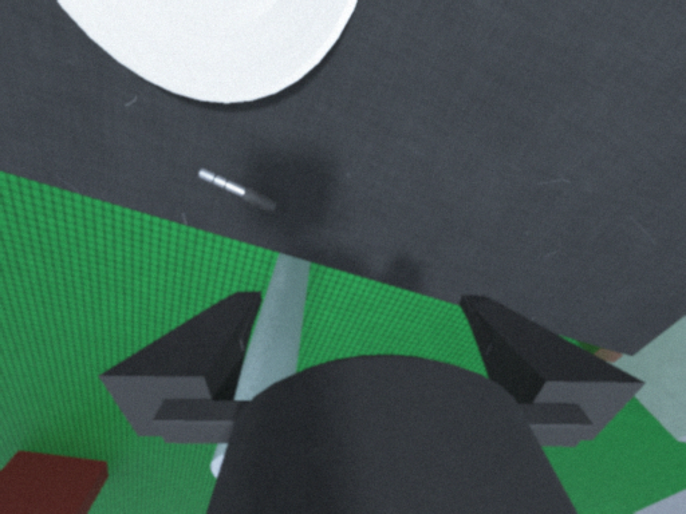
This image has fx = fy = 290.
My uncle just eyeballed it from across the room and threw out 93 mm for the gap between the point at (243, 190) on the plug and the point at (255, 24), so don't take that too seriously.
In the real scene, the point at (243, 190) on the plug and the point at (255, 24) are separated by 88 mm, point to point.
